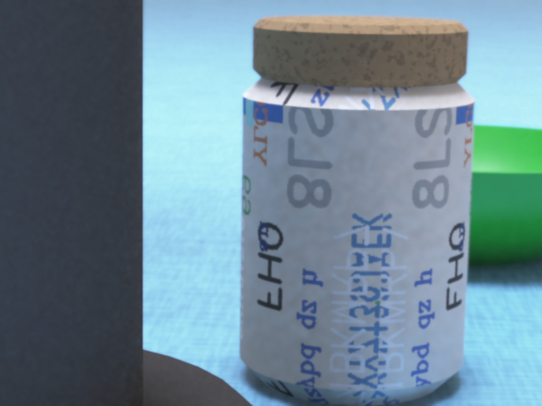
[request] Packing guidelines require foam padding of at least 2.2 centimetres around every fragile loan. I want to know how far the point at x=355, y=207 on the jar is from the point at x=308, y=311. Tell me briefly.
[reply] I get 2.9 centimetres.
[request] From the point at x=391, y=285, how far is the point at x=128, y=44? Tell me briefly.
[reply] That's roughly 14.1 centimetres.
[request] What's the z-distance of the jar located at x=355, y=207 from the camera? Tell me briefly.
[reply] Somewhere near 32.4 centimetres.
